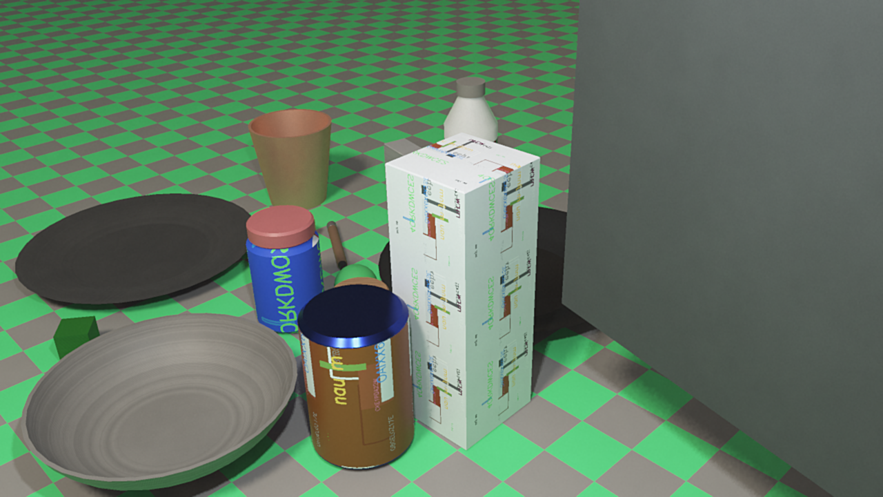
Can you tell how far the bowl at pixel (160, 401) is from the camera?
Roughly 63.8 cm
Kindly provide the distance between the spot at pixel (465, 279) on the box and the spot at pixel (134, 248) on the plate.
Roughly 47 cm
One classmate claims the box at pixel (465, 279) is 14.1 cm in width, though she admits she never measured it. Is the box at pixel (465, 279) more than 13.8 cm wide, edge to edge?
No
